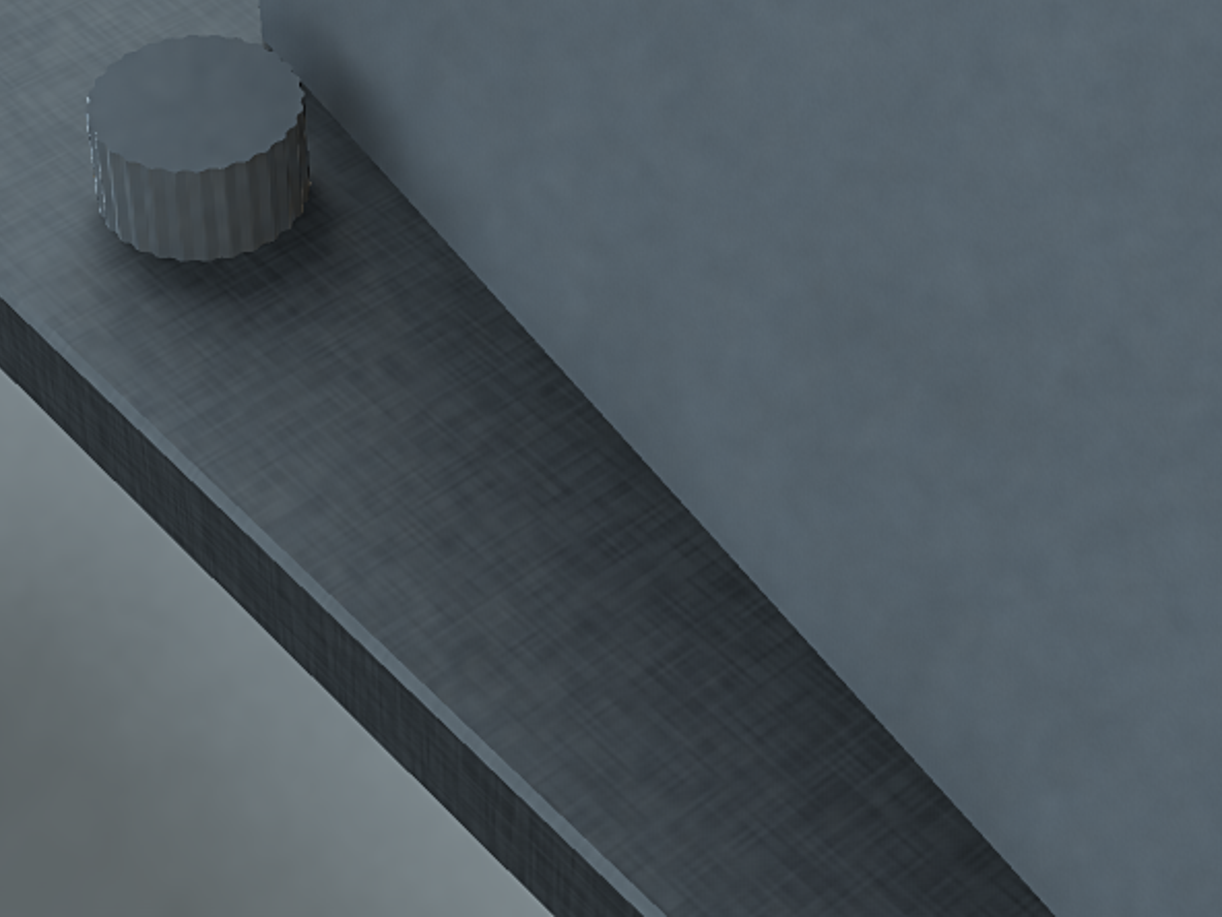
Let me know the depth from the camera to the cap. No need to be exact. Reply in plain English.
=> It's roughly 58 centimetres from the lens.
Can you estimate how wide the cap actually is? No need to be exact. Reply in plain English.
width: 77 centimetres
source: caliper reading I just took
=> It looks closer to 5 centimetres, so I'd double-check that 77 centimetres.
